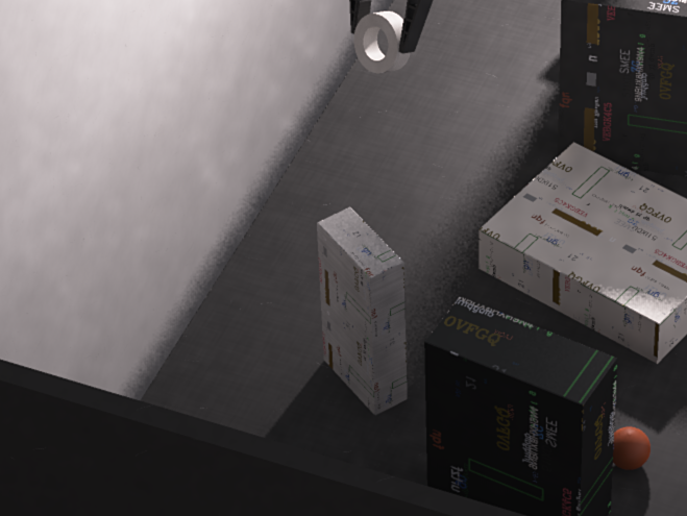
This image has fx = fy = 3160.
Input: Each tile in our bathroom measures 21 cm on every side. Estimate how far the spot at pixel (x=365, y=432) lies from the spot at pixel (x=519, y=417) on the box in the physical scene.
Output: Roughly 25 cm
